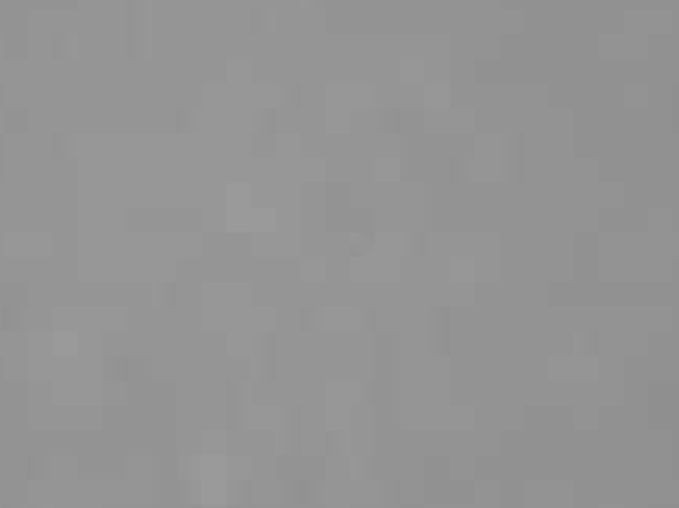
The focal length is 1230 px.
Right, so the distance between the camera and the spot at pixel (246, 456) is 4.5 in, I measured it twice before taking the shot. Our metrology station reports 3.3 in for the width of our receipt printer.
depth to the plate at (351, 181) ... 4.3 in
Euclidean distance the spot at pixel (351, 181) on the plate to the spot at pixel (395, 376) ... 0.7 in
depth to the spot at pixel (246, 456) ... 4.5 in
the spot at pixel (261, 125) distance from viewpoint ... 4.2 in
